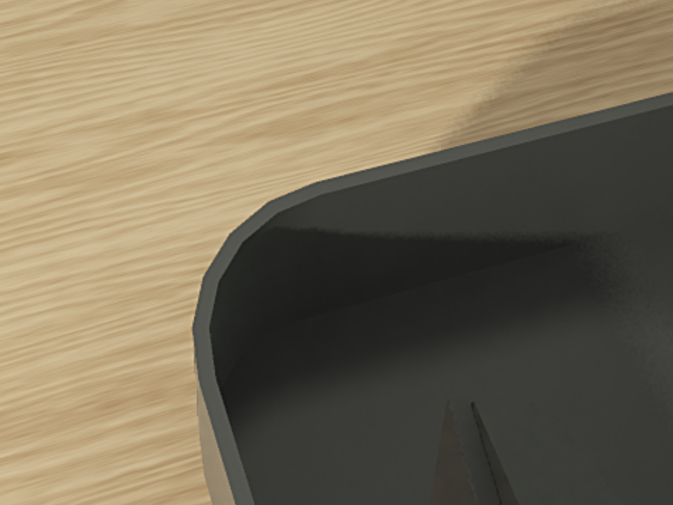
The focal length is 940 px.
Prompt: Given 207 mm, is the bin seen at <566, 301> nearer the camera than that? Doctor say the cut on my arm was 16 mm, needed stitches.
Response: No

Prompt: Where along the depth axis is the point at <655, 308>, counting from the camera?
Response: About 313 mm.

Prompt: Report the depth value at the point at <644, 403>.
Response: The depth is 297 mm.

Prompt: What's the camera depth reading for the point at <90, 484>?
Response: Around 268 mm.

